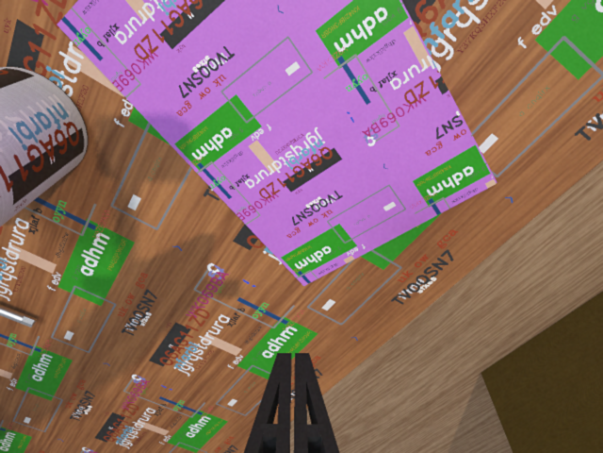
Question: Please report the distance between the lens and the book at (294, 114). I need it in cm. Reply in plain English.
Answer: That's 25cm.

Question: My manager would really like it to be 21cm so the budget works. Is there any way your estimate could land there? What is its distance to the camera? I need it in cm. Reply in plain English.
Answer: The book at (294, 114) sits about 25cm away.

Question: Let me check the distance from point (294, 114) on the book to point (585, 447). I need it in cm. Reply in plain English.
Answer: approx 138cm

